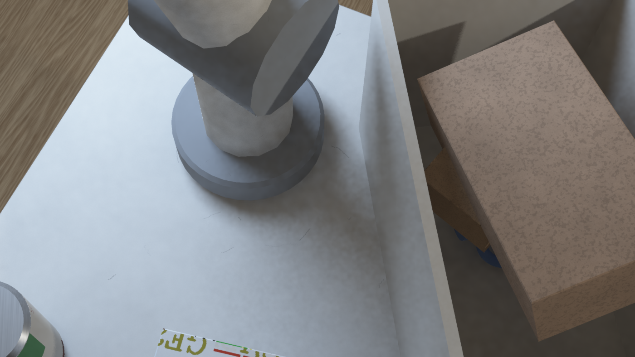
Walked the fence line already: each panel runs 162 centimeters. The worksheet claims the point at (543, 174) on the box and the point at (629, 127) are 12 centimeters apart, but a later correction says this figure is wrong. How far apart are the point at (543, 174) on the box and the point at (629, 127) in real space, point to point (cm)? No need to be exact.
16 centimeters

